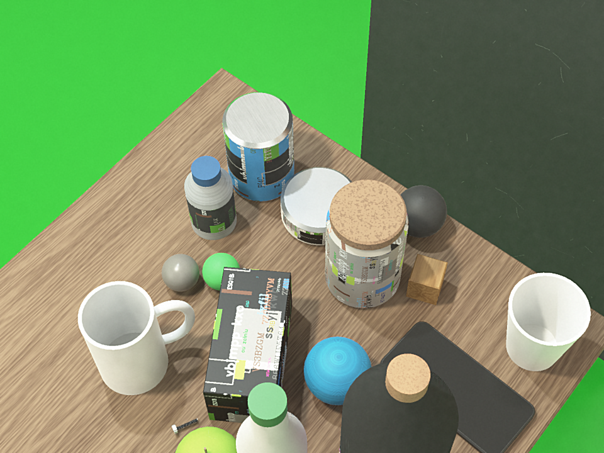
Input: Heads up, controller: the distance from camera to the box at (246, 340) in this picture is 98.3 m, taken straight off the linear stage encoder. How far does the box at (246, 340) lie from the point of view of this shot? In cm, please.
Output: About 98.3 centimeters, going by the photo. Is 98.3 m a typo?
